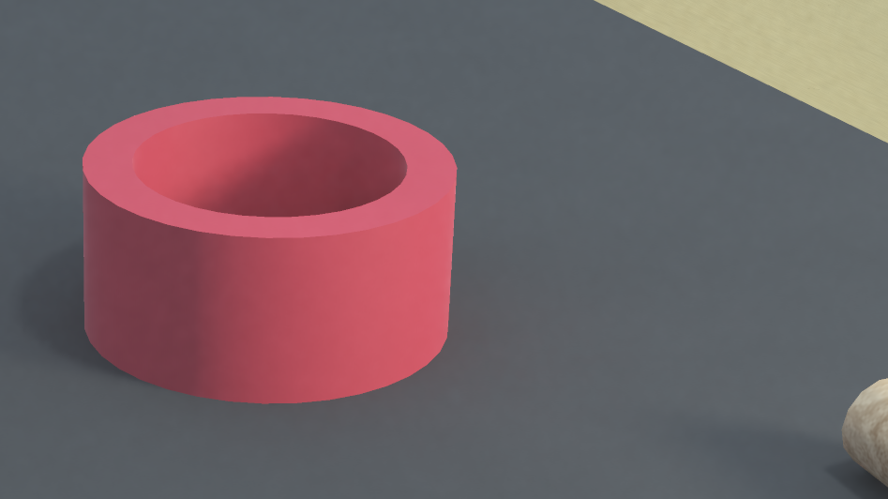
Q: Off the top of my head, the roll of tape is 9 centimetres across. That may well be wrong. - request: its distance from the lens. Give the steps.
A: Actual span ≈ 10.0 cm
Edge pixels: (83, 249), (451, 249)
Apparent span = 451 − 83 = 368 px
Focal length ≈ 2550 px
Depth = focal length × actual span / apparent span = 2550 × 10.0 / 368 = 69.3 cm
